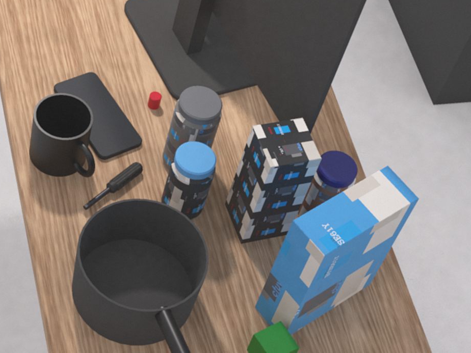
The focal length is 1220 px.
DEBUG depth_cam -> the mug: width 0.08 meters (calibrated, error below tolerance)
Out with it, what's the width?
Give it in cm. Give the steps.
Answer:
Physical size ≈ 8.0 cm, as given
No estimate is needed, so the answer is 8.0 cm.
